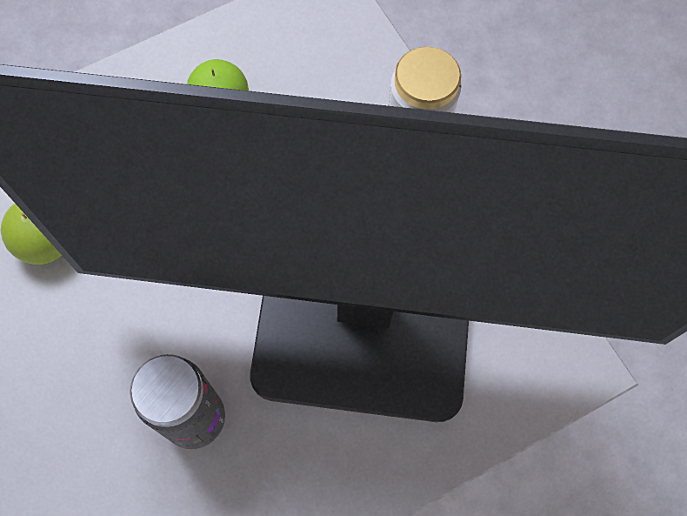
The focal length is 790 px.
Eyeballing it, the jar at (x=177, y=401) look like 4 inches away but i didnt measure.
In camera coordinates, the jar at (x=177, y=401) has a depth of 25.9 inches.
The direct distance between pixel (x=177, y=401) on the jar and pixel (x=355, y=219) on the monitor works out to 9.2 inches.
